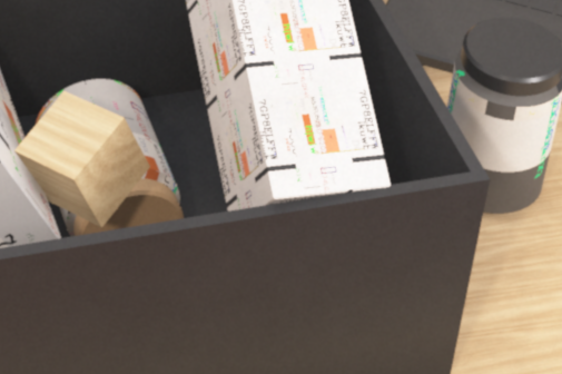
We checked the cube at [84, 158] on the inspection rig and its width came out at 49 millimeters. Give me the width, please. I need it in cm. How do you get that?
Actual span ≈ 4.9 cm, as given
No estimate is needed, so the answer is 4.9 cm.
